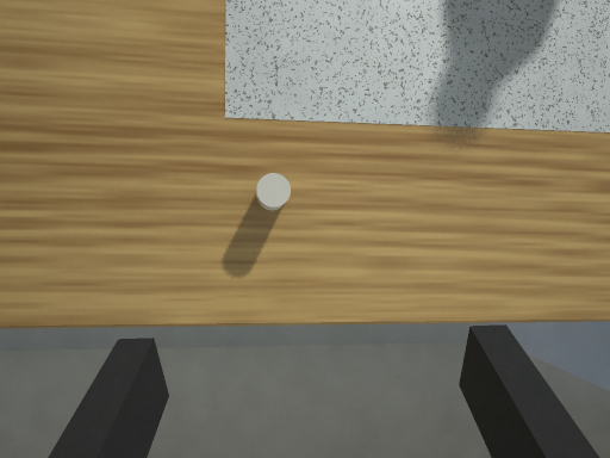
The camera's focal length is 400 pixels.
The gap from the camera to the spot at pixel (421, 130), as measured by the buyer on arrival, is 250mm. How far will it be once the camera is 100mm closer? 150mm.
